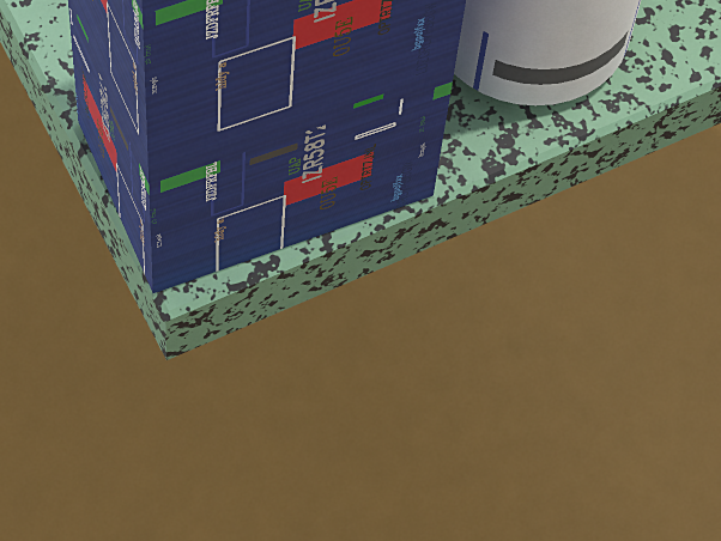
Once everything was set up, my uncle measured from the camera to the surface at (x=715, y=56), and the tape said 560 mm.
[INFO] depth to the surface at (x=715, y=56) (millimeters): 560
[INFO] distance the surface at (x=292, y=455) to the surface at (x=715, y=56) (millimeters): 603
